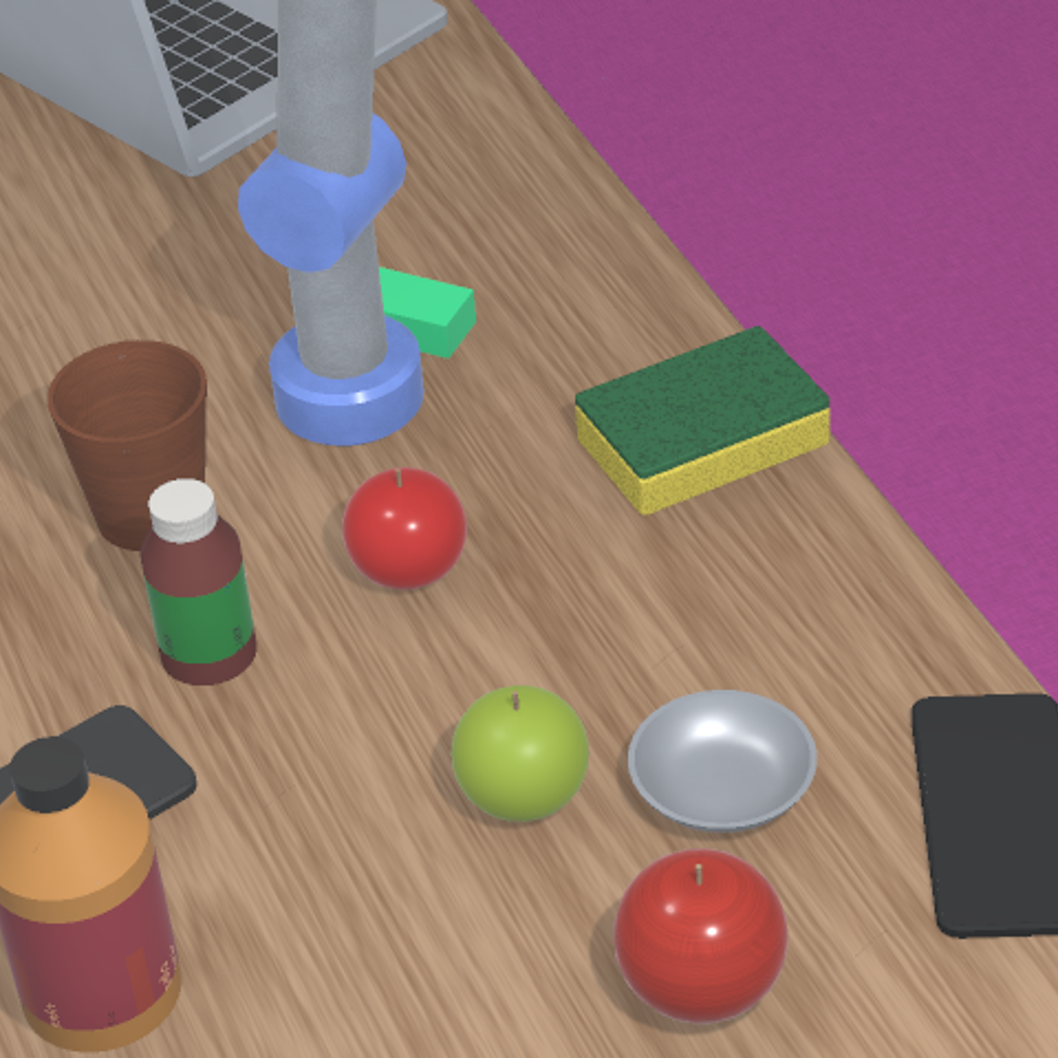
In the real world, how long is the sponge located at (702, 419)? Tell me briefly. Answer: Roughly 4.6 inches.
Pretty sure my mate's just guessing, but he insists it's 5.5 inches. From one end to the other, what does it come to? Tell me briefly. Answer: My estimate is 4.6 inches.
